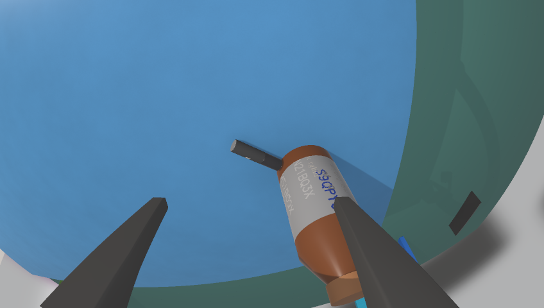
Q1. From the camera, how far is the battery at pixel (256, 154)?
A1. 17 cm

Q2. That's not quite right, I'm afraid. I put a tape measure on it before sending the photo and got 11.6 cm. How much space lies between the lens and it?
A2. 11.6 cm

